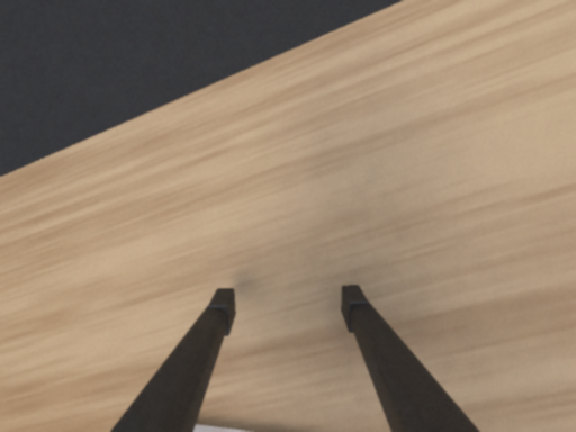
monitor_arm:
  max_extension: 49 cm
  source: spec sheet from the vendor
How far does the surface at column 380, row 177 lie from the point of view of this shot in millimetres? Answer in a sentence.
Its depth is about 139 millimeters.
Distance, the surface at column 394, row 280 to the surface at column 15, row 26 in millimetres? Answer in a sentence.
I get 1676 millimeters.
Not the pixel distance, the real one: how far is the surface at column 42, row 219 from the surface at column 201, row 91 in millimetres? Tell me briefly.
Around 123 millimeters, point to point.
